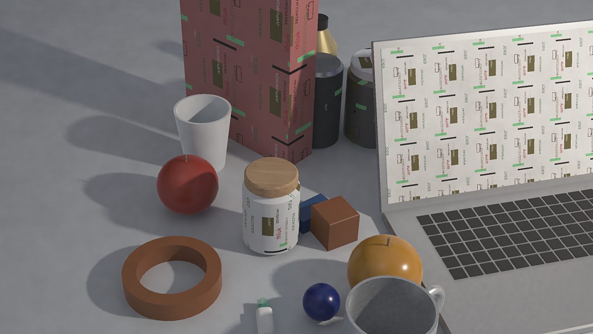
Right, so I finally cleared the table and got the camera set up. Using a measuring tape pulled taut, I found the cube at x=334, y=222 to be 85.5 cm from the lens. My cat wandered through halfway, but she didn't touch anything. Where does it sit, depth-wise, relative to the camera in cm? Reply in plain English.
I'll go with the given 85.5 centimeters.
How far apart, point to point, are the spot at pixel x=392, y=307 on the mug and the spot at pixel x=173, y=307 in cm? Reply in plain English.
Straight line: 22.5 centimeters.
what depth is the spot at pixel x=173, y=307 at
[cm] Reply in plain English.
It's 77.2 centimeters away.
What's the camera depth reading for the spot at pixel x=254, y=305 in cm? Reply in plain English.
That's 80.5 centimeters.
